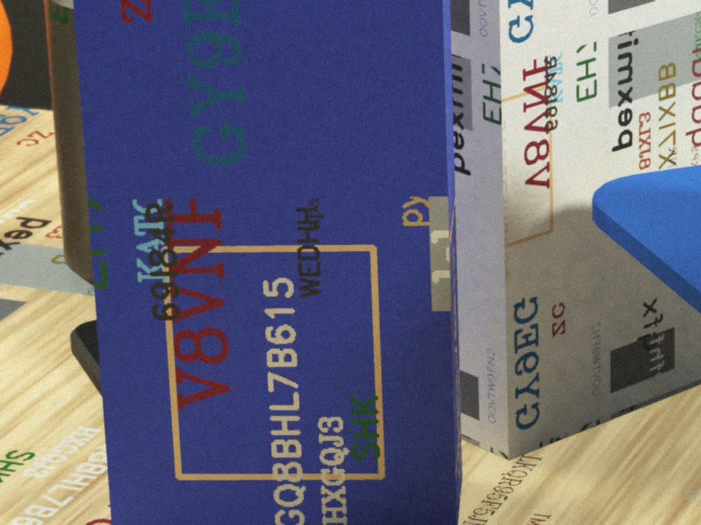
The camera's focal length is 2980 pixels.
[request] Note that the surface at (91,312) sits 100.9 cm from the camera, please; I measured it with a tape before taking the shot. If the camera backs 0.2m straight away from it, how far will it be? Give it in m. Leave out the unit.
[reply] 1.209
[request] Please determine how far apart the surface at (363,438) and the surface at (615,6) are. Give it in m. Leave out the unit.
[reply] 0.147
